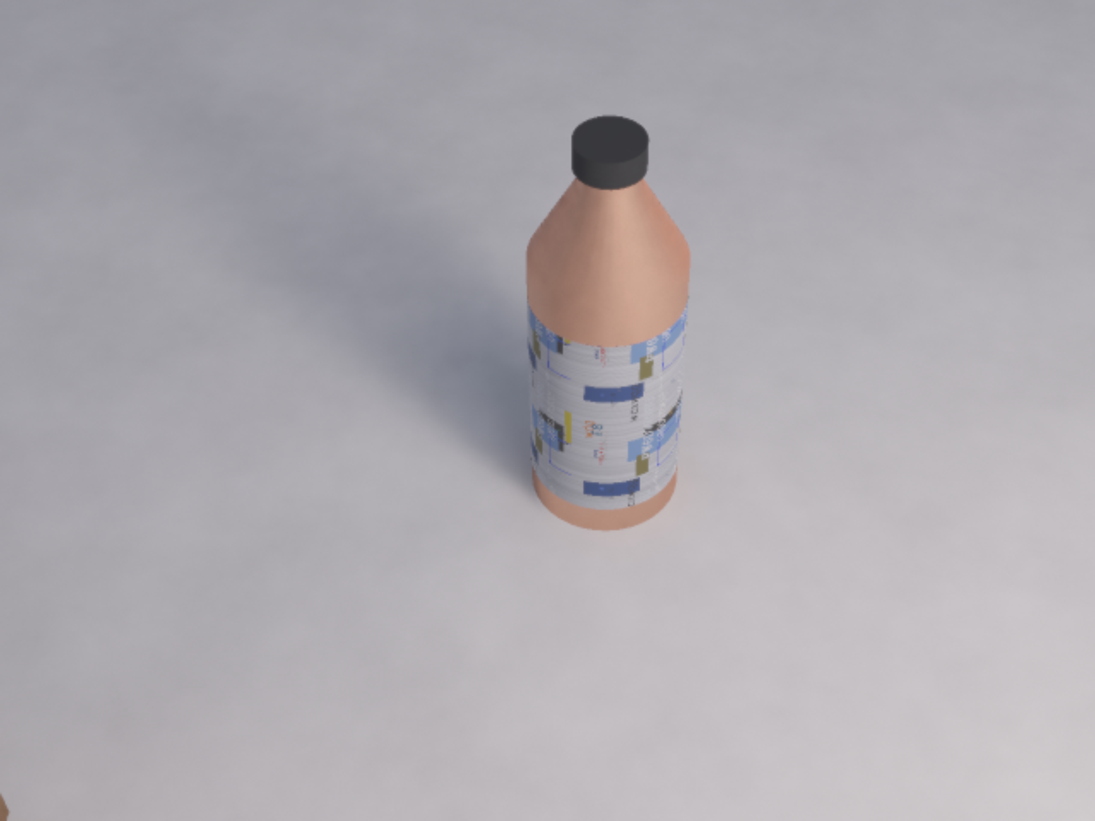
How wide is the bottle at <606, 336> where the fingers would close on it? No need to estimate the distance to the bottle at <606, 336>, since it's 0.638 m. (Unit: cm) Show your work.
Depth ≈ 63.8 cm (from the question)
Edge pixels: (527, 322), (685, 322)
Apparent span = 685 - 527 = 158 px
Focal length ≈ 1720 px
Actual span = depth × apparent span / focal length = 63.8 × 158 / 1720 = 5.9 cm
